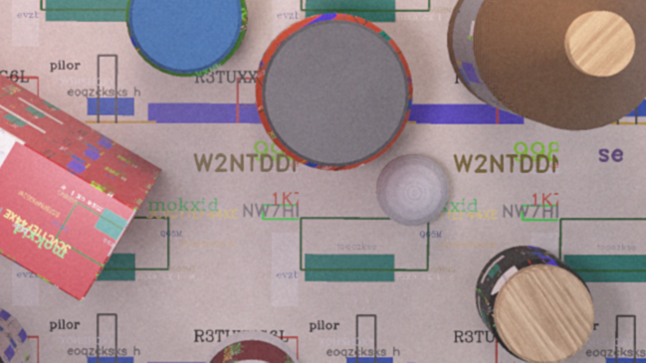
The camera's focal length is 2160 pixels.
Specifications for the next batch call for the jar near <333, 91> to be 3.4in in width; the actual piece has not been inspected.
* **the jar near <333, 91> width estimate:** 3.5in
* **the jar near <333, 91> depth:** 46.7in
